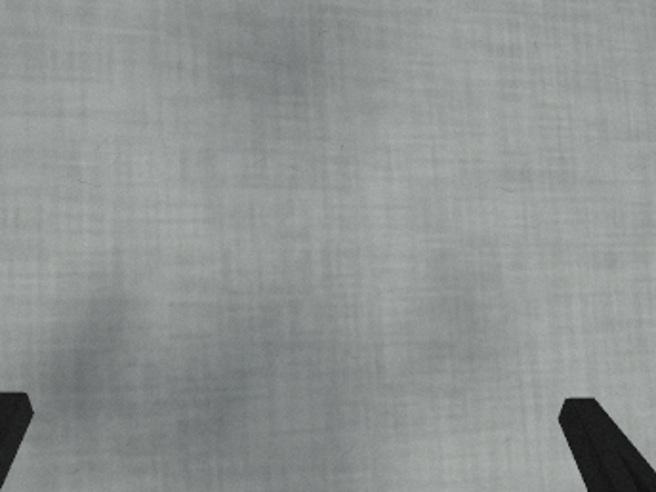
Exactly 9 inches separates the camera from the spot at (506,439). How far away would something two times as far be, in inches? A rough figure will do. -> 18 inches
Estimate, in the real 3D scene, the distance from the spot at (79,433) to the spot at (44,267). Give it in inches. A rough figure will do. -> approx. 2 inches
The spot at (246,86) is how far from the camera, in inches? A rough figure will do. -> approx. 9 inches
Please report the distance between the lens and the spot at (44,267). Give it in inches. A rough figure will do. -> approx. 8 inches
